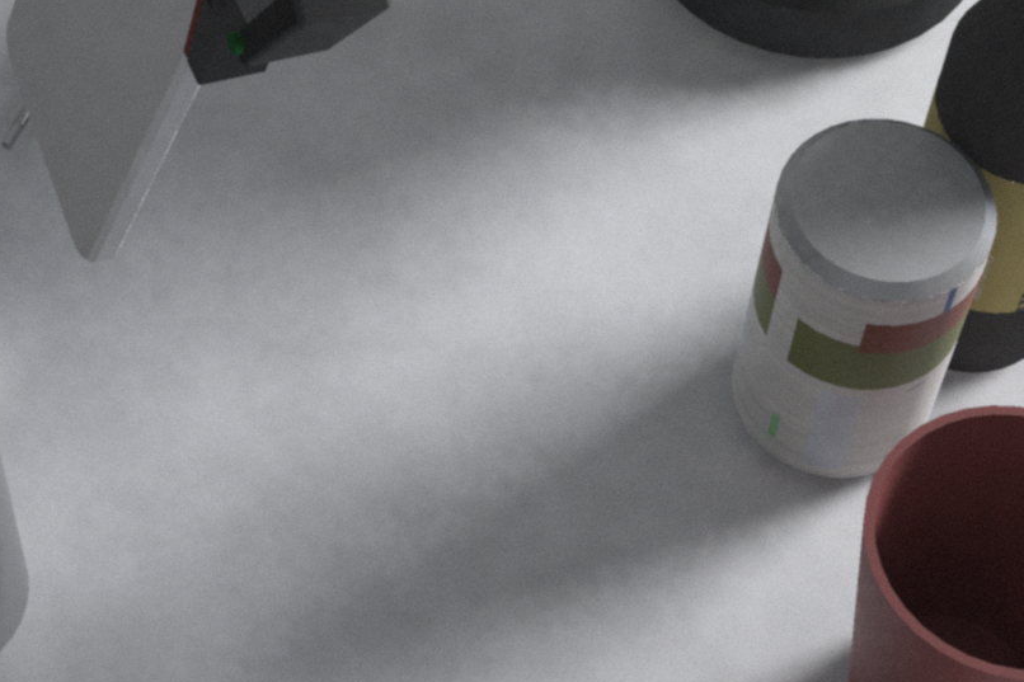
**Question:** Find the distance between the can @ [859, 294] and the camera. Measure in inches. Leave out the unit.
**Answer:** 32.1

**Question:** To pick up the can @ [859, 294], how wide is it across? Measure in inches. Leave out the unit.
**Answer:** 2.5

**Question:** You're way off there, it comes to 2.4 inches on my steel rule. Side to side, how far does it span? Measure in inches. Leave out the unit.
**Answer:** 2.4

